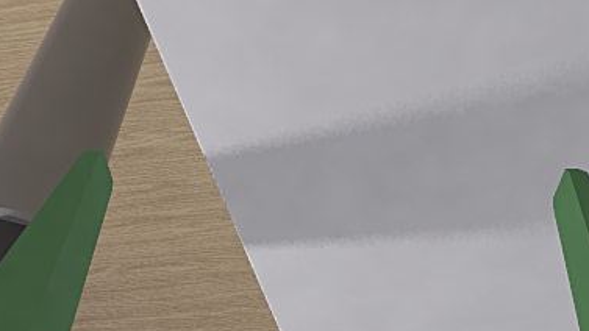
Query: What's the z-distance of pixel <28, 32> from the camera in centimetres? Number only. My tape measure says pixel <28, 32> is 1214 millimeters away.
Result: 121.4
